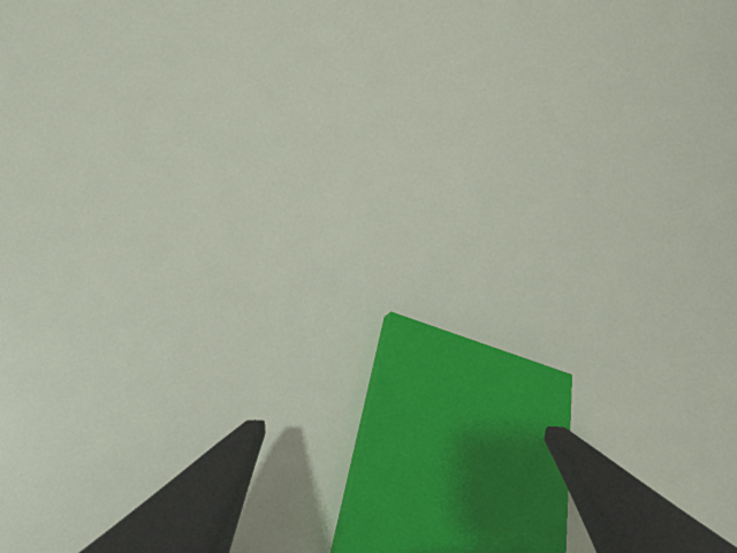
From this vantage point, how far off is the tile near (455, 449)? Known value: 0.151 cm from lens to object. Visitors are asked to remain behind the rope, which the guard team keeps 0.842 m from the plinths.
Roughly 0.151 m. The 0.151 cm figure must have the wrong number or unit.
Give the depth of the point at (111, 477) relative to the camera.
0.124 m
